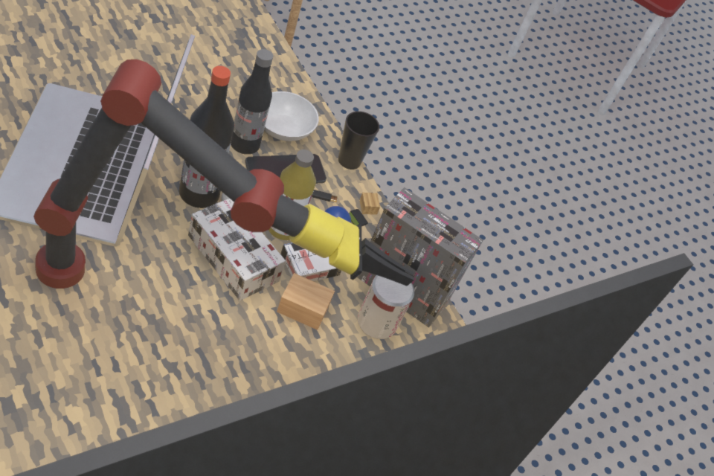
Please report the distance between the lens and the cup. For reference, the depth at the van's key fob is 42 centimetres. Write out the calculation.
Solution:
Actual size ≈ 5.8 cm
Opposite edges: (343, 133), (369, 147)
Size in the image = √((369 - 343)² + (147 - 133)²) = 30 px
Focal length ≈ 930 px
Depth = focal length · actual size / size in the image = 930 · 5.8 / 30 = 179.8 cm
